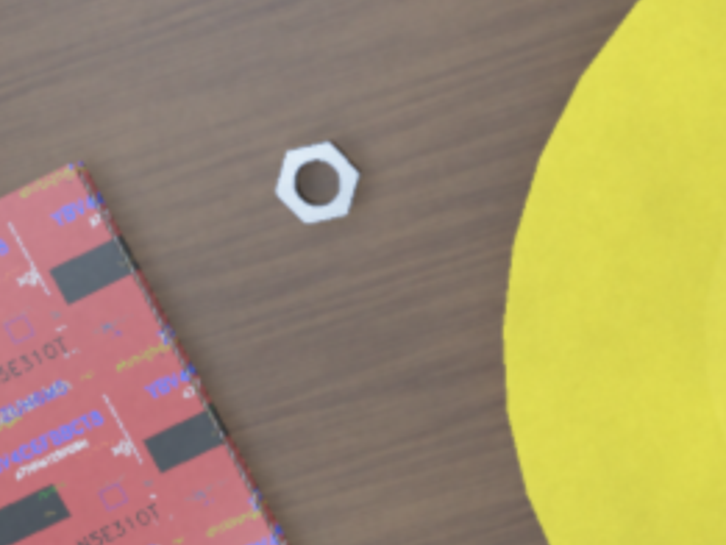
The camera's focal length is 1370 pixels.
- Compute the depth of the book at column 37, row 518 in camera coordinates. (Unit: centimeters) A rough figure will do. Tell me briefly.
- Around 39 cm.
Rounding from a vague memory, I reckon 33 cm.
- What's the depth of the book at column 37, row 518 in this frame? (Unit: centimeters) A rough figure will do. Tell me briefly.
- The camera is 39 cm from the book at column 37, row 518.
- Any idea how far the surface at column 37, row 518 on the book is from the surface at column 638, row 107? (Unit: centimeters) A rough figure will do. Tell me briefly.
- approx 20 cm
